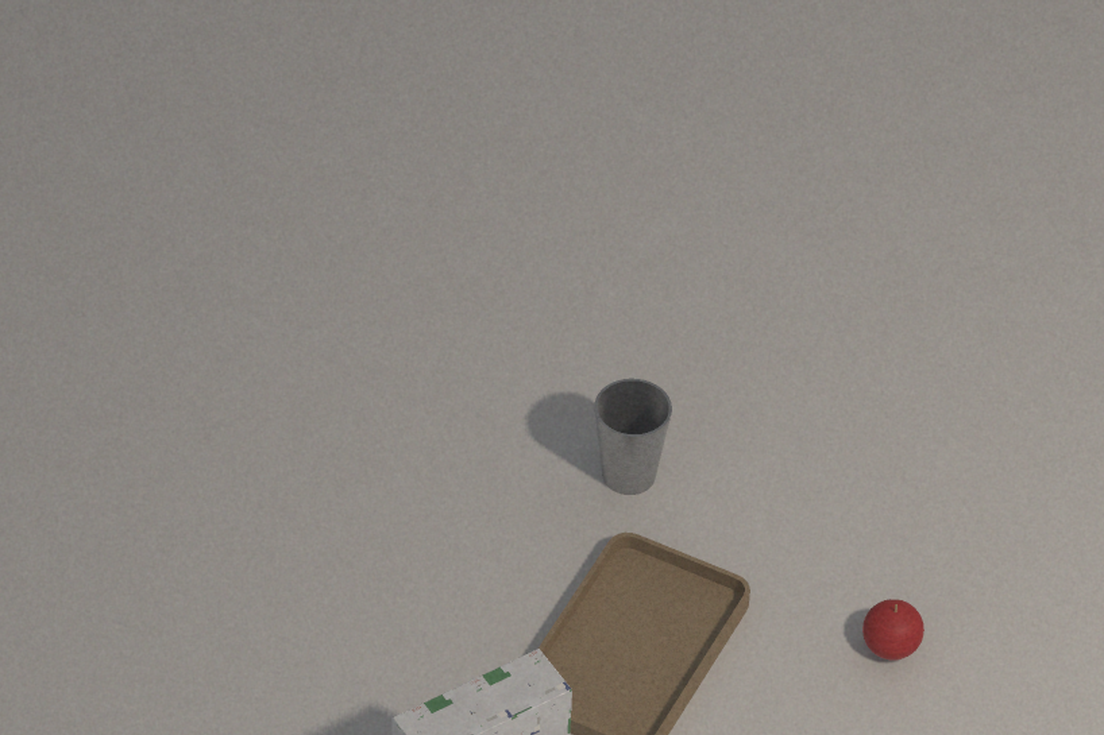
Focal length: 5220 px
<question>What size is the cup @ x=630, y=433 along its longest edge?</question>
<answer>0.12m.</answer>
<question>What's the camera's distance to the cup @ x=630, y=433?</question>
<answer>5.36m.</answer>
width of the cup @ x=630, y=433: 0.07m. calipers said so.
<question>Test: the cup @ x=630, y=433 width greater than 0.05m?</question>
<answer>Yes.</answer>
